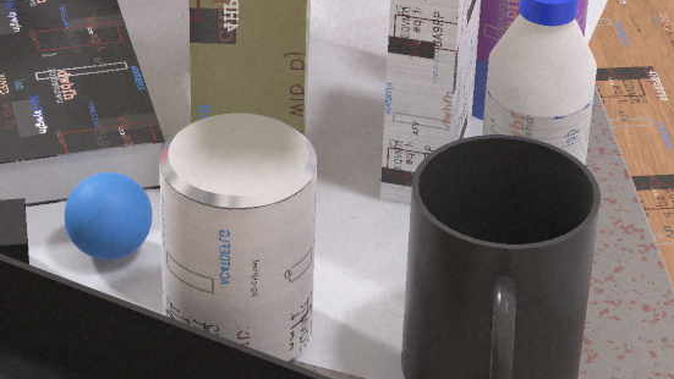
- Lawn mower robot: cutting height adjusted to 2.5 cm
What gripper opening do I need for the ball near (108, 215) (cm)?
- About 4.4 cm.
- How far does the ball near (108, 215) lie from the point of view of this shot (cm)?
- About 102.4 cm.
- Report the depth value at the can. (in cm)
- About 92.9 cm.
